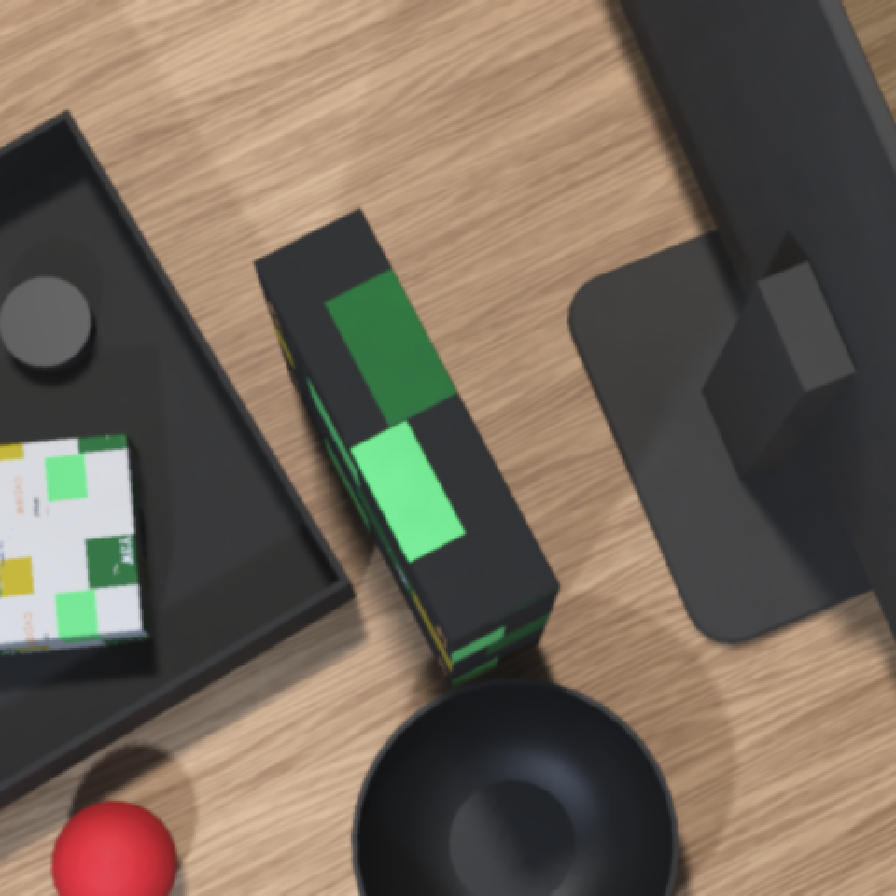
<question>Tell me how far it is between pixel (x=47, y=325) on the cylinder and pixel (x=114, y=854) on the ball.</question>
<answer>0.29 m</answer>
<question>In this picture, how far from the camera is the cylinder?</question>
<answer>1.44 m</answer>
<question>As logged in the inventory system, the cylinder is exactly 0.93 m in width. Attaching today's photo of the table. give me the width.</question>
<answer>That 0.93 m doesn't fit this picture. I'd estimate 0.06 m.</answer>
